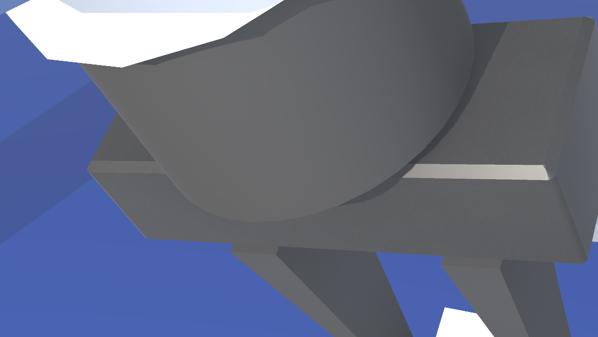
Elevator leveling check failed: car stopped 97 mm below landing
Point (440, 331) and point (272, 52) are 160 mm apart.
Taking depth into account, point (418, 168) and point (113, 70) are 59 mm apart.
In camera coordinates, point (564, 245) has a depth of 199 mm.
